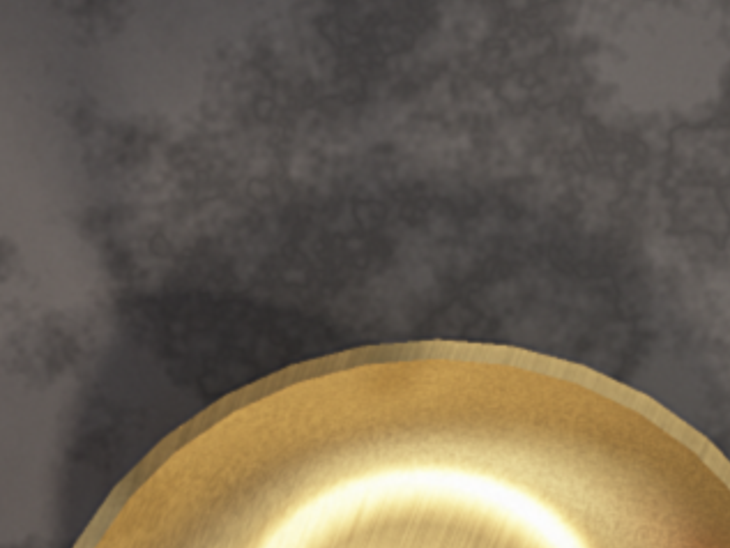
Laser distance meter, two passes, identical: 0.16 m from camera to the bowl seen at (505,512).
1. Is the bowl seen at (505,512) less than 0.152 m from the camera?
no
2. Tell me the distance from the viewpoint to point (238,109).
about 0.157 m
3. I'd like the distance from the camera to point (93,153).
about 0.156 m
